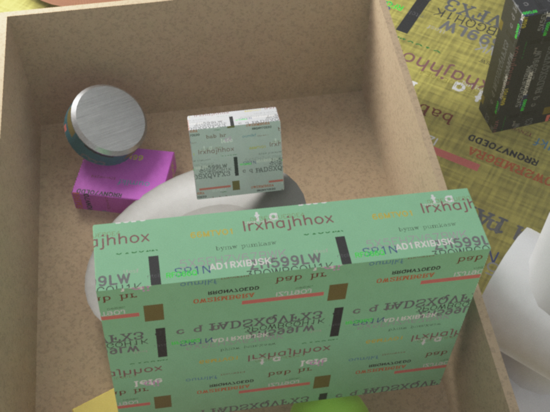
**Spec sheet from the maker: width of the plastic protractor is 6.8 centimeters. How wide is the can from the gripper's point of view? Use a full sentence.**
The can measures 8.3 centimeters across.

